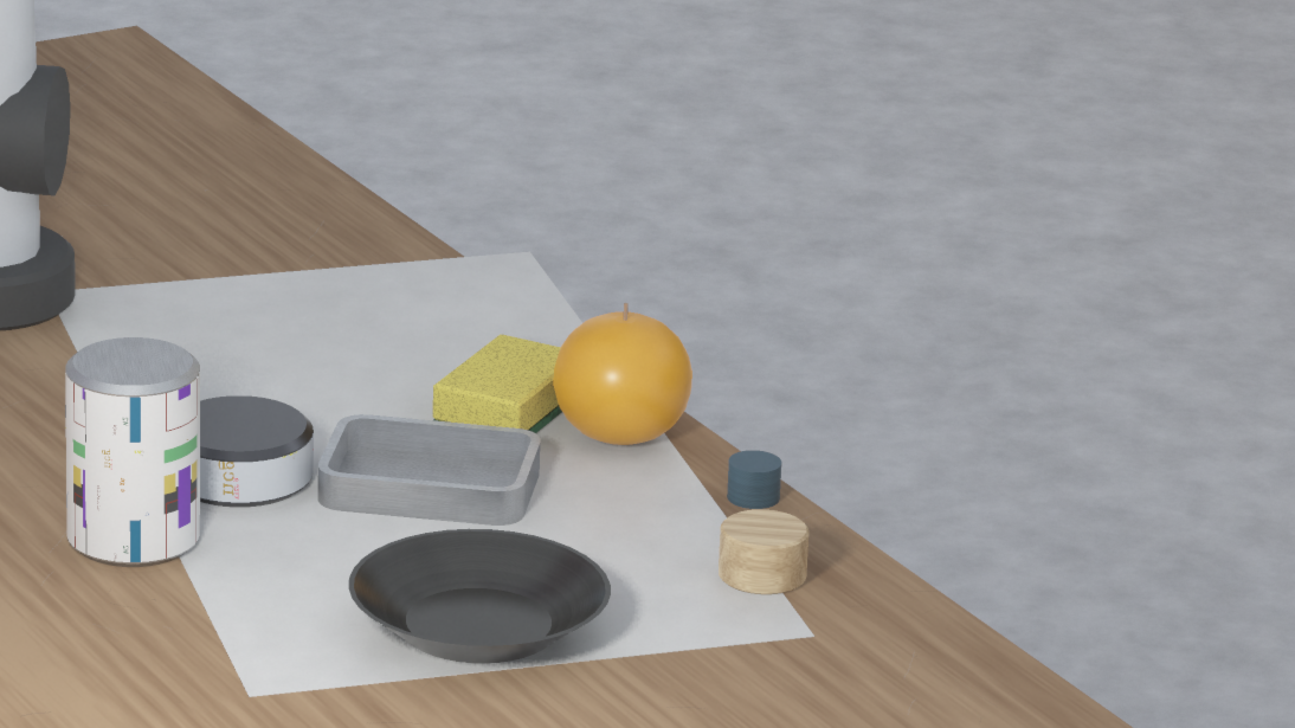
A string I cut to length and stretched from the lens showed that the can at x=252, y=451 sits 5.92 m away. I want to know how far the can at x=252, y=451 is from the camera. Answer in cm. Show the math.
Depth ≈ 592.0 cm (from the question)
No estimate is needed, so the answer is 592.0 cm.
